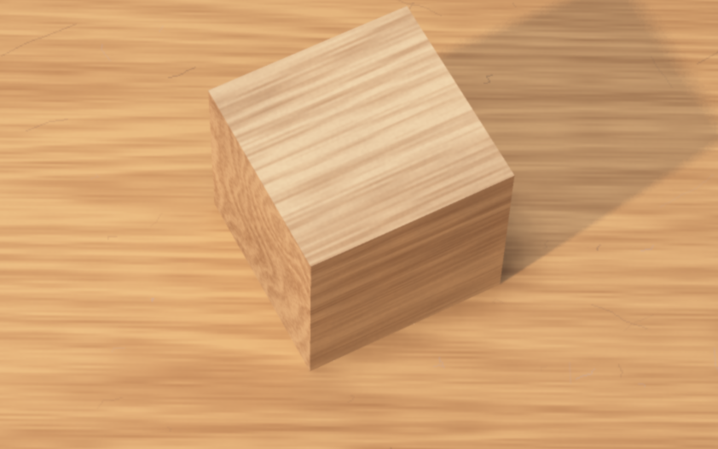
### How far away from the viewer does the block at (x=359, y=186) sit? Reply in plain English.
Roughly 20.6 inches.

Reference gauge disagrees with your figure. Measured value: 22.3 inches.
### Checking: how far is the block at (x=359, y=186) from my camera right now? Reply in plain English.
The depth is 22.3 inches.

